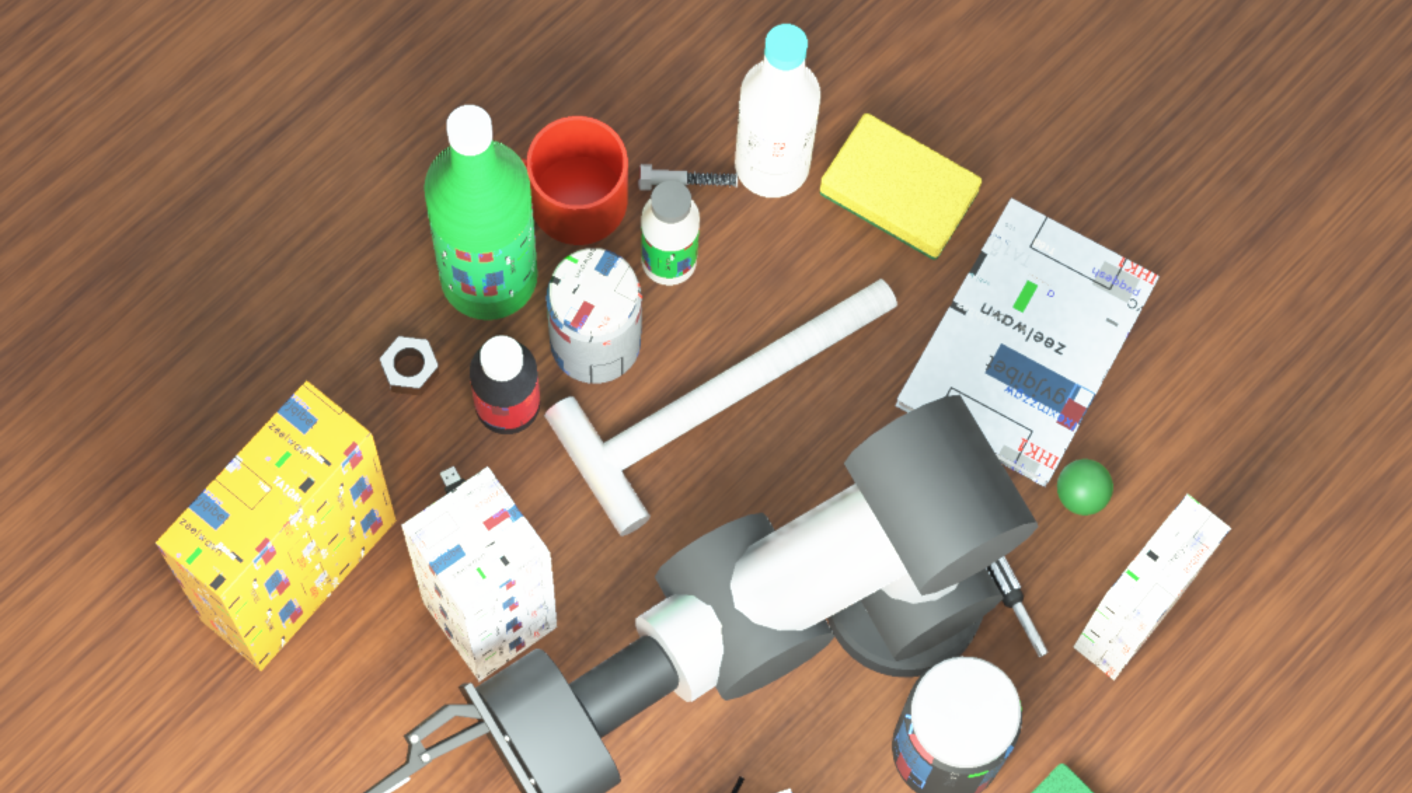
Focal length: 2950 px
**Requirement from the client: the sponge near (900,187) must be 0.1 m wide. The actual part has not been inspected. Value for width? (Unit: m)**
0.08

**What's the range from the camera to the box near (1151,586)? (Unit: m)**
2.07

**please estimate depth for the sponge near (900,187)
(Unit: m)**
2.32

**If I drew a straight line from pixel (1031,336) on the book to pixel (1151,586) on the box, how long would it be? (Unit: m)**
0.29

